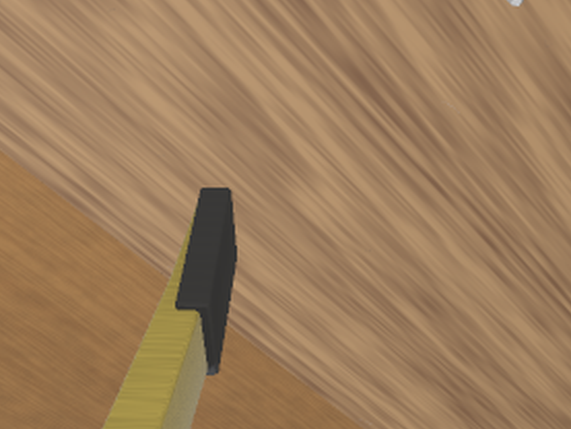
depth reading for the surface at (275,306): 20.5 inches
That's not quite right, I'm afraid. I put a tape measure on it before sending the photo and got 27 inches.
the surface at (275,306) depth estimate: 27 inches
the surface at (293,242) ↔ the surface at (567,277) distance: 7.7 inches
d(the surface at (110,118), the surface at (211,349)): 15.4 inches
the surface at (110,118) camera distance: 22.5 inches
